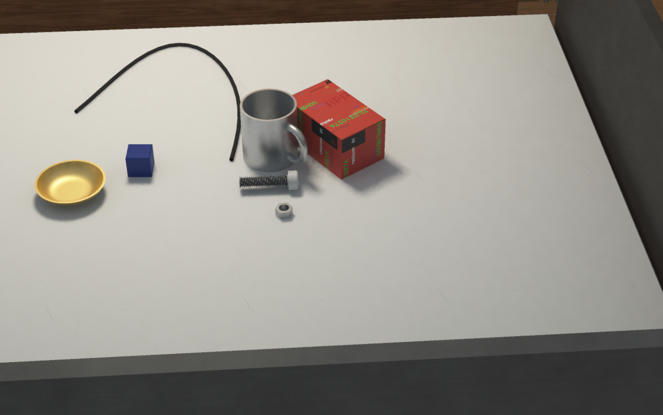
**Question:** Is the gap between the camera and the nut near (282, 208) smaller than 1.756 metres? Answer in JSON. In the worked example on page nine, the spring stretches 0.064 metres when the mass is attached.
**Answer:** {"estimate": true}

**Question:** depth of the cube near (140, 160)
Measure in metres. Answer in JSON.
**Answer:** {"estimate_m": 1.515}

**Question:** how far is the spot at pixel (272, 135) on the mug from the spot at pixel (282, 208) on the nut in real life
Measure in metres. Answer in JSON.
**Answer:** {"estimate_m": 0.097}

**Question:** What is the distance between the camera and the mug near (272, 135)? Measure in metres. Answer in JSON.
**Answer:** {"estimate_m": 1.504}

